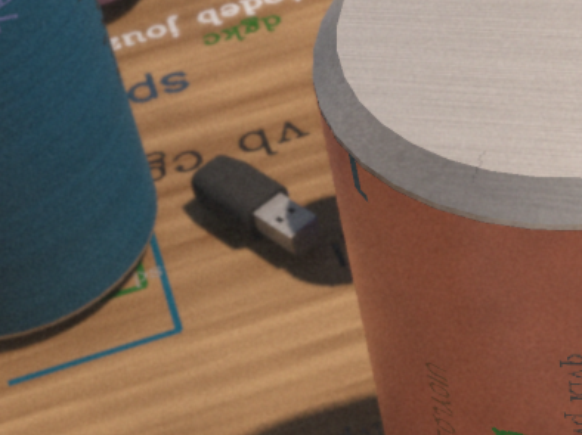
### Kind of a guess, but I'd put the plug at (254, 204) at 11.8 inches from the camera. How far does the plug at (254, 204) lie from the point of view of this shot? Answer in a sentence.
It's about 13.7 inches away.

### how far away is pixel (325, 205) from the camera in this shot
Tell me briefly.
Around 14.2 inches.

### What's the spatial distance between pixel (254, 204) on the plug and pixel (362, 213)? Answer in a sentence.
I get 5.2 inches.

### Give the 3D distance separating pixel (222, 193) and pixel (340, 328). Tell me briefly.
~1.7 inches

